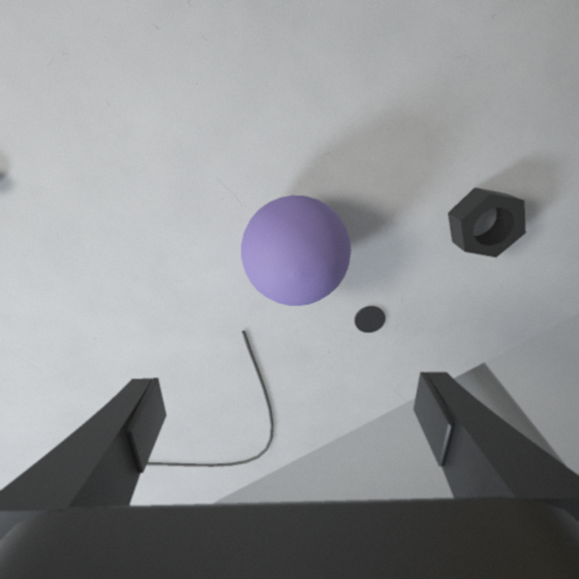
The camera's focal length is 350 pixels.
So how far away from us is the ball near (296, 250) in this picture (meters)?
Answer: 0.179m
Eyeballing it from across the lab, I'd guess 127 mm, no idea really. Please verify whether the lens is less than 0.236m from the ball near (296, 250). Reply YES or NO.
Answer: YES
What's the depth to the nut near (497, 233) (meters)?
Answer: 0.232m
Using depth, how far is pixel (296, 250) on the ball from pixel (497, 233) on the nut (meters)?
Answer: 0.147m
